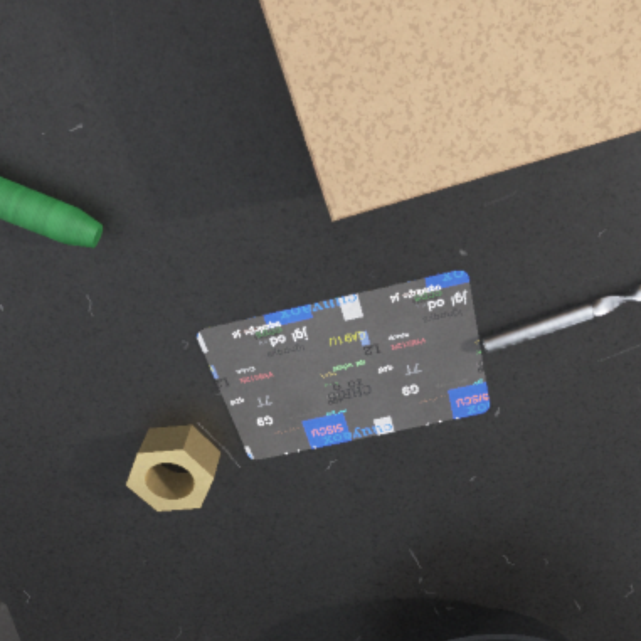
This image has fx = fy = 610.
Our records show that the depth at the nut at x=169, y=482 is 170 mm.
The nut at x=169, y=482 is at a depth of 170 mm.
